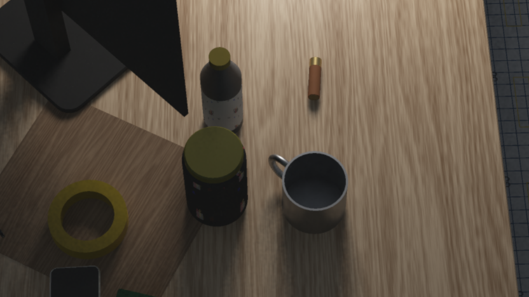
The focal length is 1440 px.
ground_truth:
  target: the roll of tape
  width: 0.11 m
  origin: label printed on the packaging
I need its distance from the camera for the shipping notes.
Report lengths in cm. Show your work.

Actual size = 11.0 cm (your figure)
Endpoints: (50, 229), (127, 209)
Apparent size = √((127 - 50)² + (229 - 209)²) = 80 px
Depth = focal length × actual size / apparent size = 1440 × 11.0 / 80 = 198.0 cm
